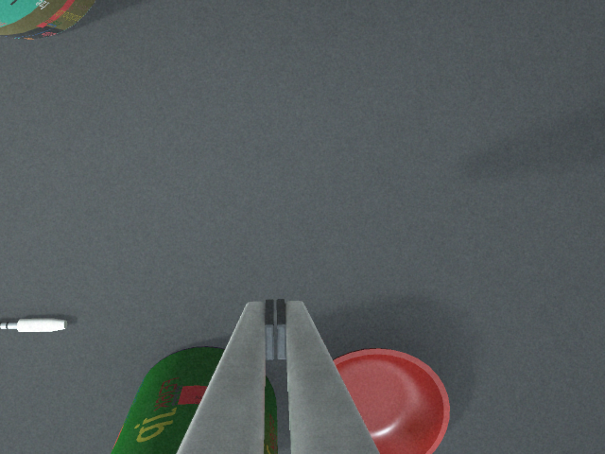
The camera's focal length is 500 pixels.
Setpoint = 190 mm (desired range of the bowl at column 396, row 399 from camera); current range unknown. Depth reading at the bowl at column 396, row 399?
270 mm
